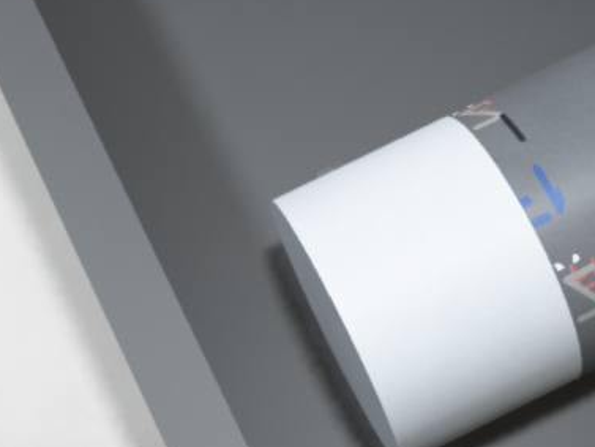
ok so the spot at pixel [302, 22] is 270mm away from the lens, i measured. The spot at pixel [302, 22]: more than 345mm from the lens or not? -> no
